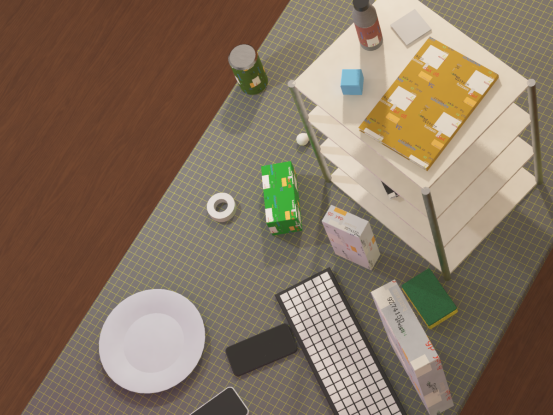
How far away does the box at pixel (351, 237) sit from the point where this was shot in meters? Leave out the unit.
2.95
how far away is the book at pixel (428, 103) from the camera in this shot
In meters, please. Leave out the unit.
2.72
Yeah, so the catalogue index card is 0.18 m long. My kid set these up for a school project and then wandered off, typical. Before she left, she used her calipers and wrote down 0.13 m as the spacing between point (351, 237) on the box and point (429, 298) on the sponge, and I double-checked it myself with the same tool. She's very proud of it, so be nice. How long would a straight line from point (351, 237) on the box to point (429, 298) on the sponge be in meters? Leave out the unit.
0.13
